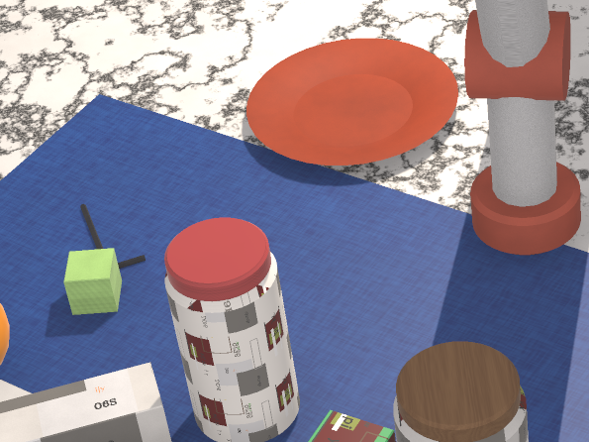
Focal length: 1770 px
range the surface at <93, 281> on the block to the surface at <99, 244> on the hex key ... 78 mm.
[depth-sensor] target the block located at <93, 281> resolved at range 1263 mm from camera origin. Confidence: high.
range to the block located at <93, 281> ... 1263 mm.
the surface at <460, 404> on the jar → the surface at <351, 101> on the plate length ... 473 mm.
